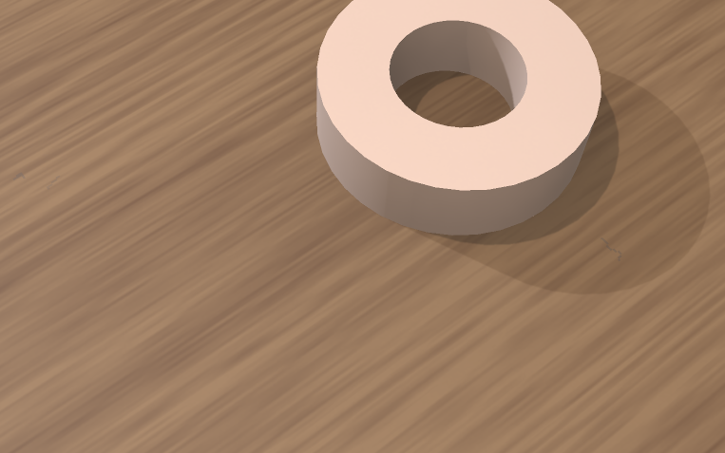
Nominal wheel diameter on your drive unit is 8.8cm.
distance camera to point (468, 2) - 26cm
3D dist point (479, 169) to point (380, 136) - 2.3cm
